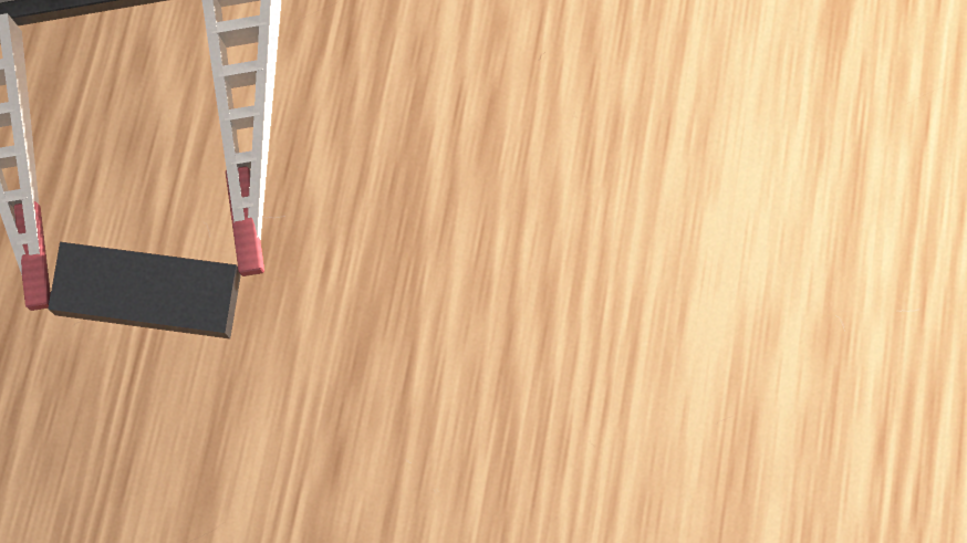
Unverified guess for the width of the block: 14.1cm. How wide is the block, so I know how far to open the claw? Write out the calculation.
Depth ≈ 102.3 cm
Endpoints: (139, 326), (149, 253)
Apparent size = √((149 - 139)² + (326 - 253)²) = 74 px
Focal length ≈ 3240 px
True size = depth · apparent size / focal length = 102.3 · 74 / 3240 = 2.3 cm
